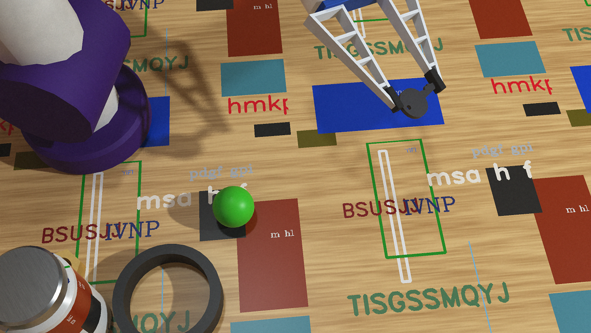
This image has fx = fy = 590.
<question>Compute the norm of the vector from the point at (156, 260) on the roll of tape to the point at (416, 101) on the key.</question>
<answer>0.274 meters.</answer>
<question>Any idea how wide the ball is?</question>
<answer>0.038 meters.</answer>
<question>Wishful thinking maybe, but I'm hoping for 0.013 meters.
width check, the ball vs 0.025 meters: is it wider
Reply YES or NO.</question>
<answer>YES.</answer>
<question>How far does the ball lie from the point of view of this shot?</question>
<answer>0.543 meters.</answer>
